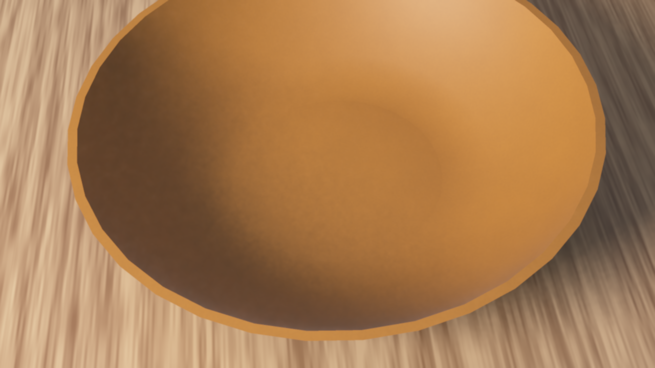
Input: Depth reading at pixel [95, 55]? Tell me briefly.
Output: It's roughly 366 mm from the lens.
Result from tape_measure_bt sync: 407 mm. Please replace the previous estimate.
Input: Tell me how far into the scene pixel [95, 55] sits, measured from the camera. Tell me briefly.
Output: The answer is 407 mm.
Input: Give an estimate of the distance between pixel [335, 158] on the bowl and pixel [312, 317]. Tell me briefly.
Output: Straight line: 84 mm.
